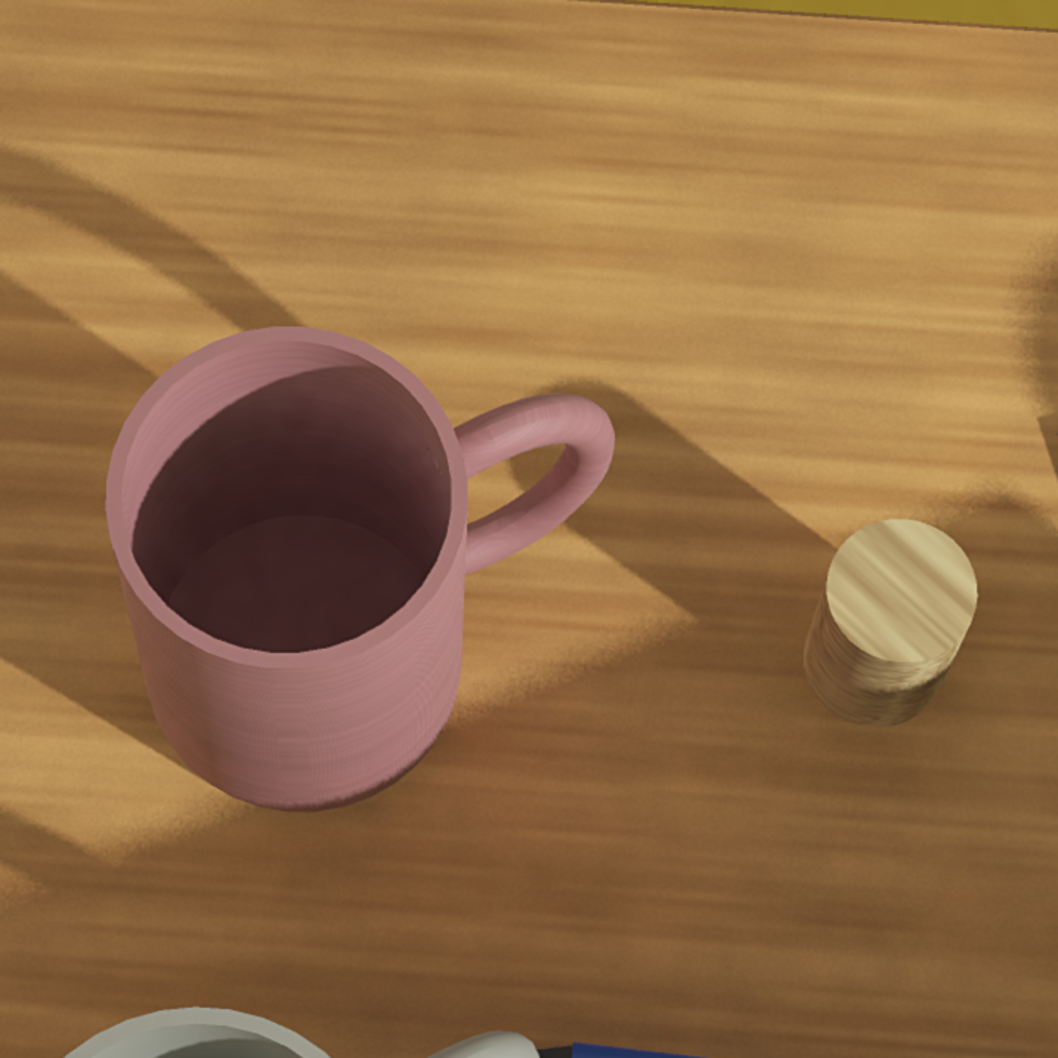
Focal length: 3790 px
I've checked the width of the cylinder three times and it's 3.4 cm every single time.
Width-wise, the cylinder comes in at 3.4 cm.
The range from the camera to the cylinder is 87.8 cm.
